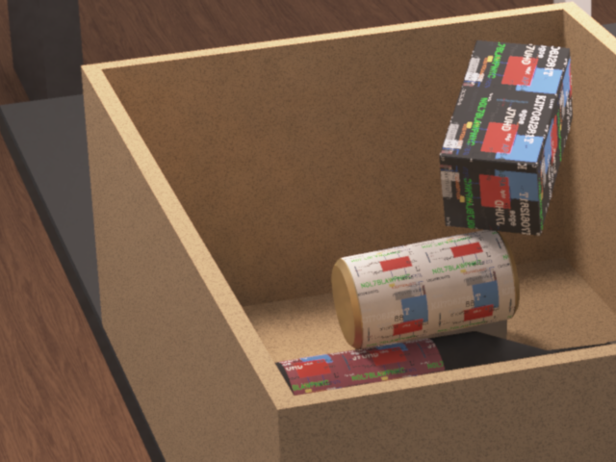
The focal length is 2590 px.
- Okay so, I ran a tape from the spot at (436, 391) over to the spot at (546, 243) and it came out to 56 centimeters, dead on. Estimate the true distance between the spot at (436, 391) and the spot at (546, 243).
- 56 centimeters
